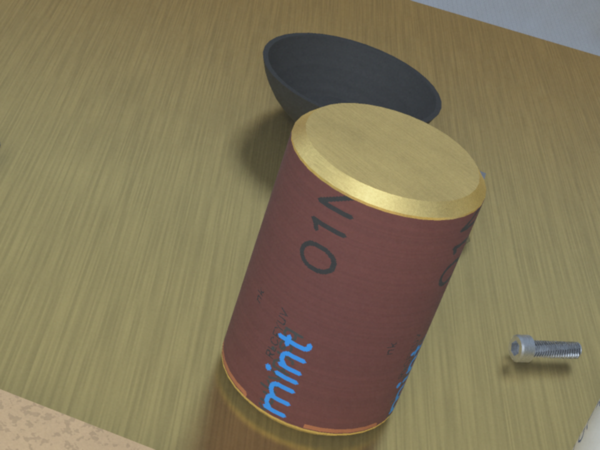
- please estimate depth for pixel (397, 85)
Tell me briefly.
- The camera is 0.721 m from pixel (397, 85).
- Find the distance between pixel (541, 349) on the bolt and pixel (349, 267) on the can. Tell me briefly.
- Around 0.159 m, point to point.
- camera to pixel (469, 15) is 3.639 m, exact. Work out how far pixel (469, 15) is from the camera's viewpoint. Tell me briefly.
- I'll go with the given 3.639 m.
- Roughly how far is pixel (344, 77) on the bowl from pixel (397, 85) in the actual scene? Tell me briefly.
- 0.032 m
